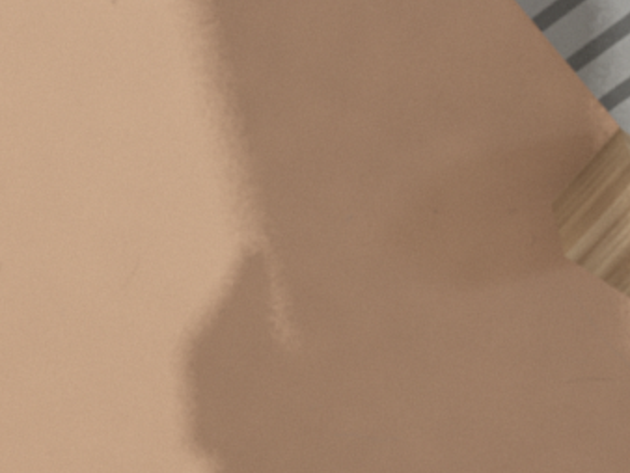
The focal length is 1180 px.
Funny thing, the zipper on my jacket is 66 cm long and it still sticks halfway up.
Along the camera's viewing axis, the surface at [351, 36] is 32.5 cm out.
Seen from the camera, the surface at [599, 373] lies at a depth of 37.9 cm.
